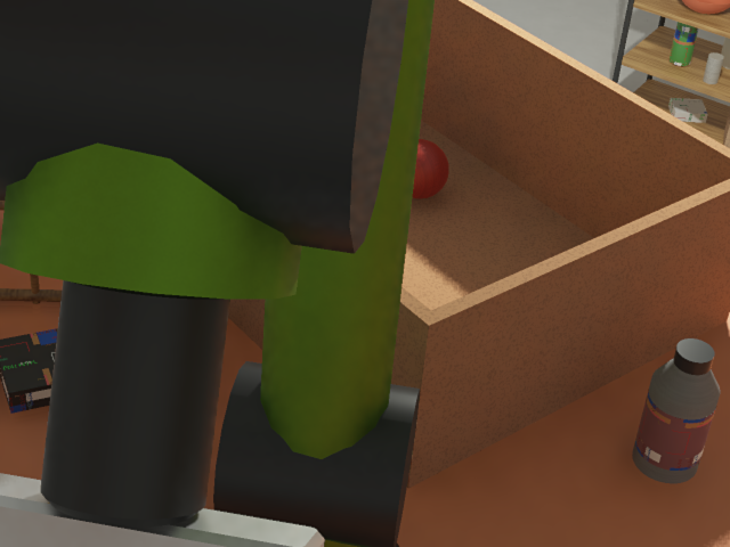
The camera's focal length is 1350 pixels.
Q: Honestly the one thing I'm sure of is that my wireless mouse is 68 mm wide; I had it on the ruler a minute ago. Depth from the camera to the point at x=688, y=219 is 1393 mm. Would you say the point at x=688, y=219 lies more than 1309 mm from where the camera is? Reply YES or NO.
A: YES
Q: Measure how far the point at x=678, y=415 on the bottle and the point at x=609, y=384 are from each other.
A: Roughly 173 mm
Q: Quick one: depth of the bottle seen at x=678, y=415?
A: Roughly 1300 mm
